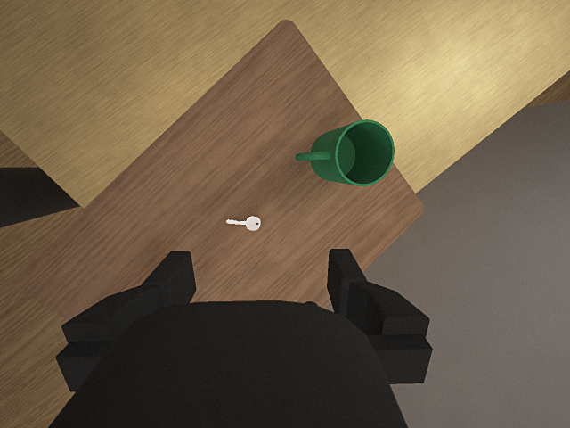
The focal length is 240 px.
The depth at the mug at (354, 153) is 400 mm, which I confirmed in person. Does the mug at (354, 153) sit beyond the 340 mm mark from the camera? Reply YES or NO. YES.
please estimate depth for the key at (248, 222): Depth: 387 mm.
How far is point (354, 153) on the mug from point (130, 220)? 363 mm
